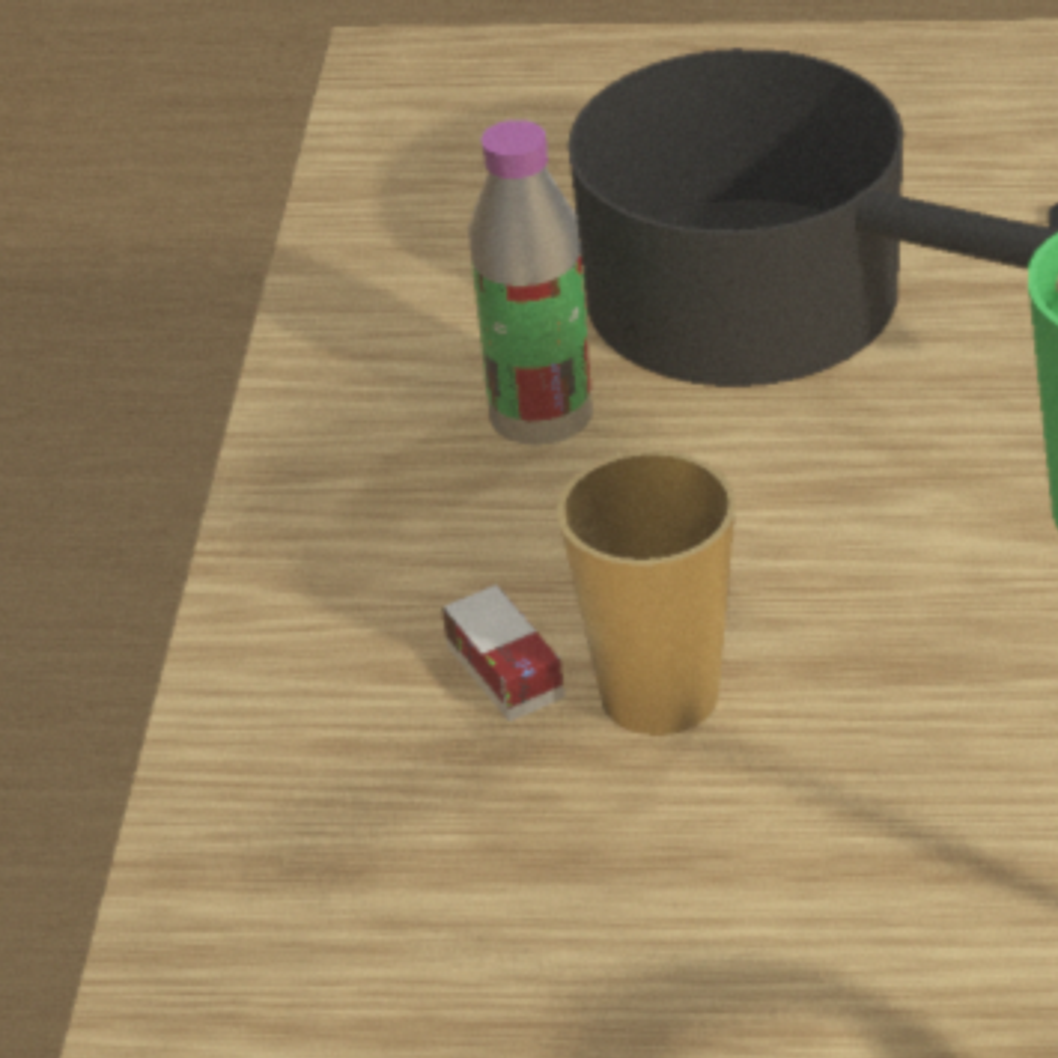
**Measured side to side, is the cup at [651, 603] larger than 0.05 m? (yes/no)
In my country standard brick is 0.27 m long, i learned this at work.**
yes

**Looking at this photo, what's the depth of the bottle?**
It's about 1.47 m away.

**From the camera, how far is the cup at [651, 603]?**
1.31 m, roughly.

